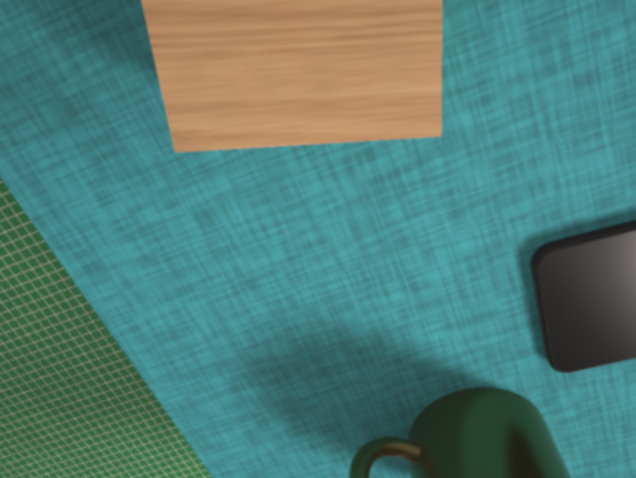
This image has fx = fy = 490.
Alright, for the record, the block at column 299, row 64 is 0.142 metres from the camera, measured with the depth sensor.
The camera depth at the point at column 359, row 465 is 0.229 metres.
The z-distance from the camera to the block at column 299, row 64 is 0.142 metres.
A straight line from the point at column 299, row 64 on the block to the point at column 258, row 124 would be 0.021 metres long.
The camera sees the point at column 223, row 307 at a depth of 0.25 metres.
